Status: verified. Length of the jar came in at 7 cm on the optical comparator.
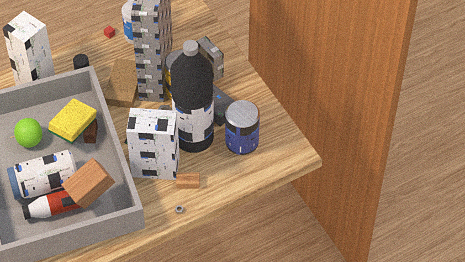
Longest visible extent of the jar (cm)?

7 cm.

